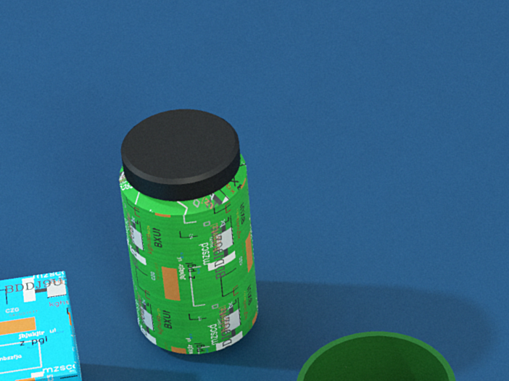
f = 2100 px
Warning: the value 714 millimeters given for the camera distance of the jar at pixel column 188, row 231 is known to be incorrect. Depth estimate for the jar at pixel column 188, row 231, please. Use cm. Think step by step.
Real size ≈ 6.4 cm
Opposite edges: (127, 239), (250, 223)
Size in the image = √((250 - 127)² + (239 - 223)²) = 124 px
Distance = focal length × real size / size in the image = 2100 × 6.4 / 124 = 108.4 cm
